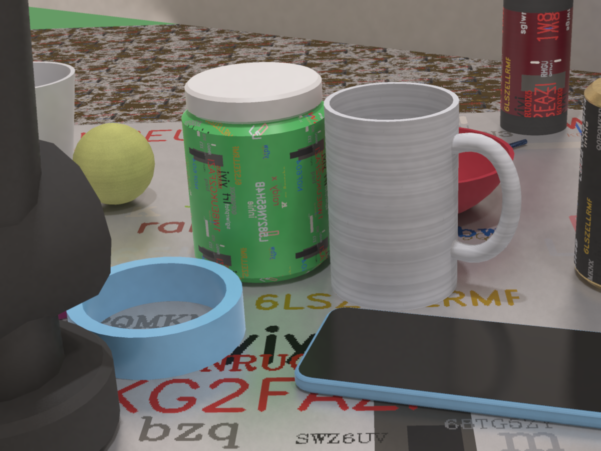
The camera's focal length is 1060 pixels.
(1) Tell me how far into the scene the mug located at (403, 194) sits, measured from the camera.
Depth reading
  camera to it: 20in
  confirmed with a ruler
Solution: 20in
